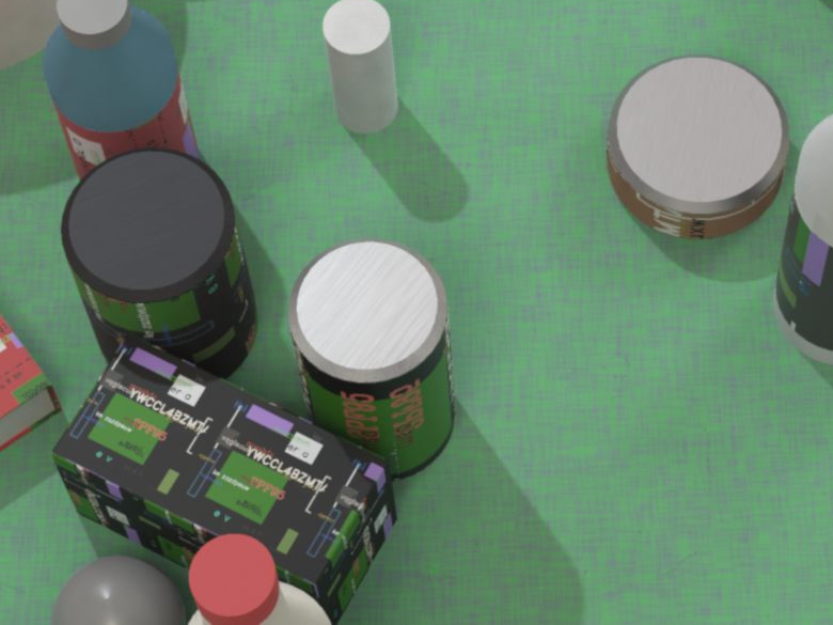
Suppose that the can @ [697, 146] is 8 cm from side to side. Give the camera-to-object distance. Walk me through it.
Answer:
Actual span = 8.0 cm, as given
Opposite edges: (607, 146), (788, 146)
Apparent span = 788 - 607 = 181 px
Focal length ≈ 2580 px
Depth = focal length * actual span / apparent span = 2580 * 8.0 / 181 = 114.0 cm
